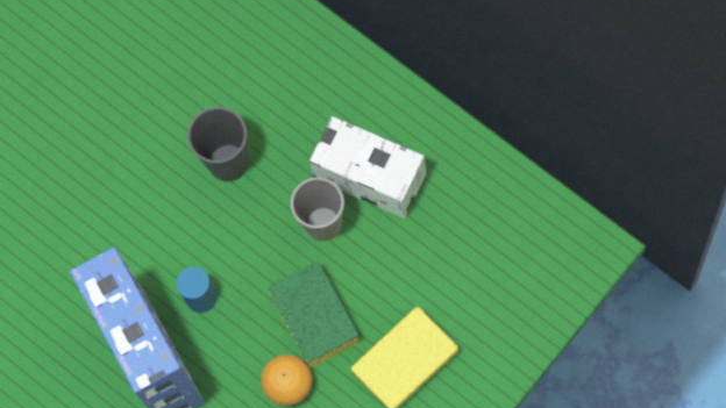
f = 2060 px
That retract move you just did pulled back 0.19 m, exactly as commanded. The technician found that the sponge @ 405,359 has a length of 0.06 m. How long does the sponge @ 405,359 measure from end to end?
0.06 m
